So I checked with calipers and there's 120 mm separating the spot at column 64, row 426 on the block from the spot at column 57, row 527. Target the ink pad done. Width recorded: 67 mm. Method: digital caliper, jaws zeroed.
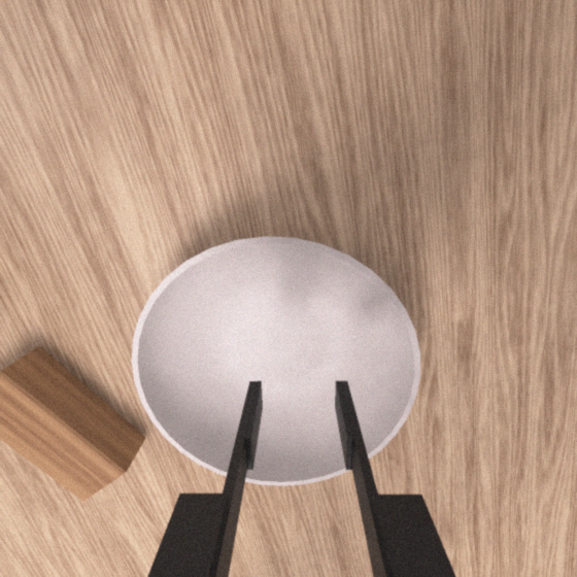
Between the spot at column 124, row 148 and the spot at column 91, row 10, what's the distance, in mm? It comes to 48 mm.
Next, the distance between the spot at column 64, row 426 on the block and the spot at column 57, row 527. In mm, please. I get 120 mm.
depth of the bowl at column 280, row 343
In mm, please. The camera is 165 mm from the bowl at column 280, row 343.
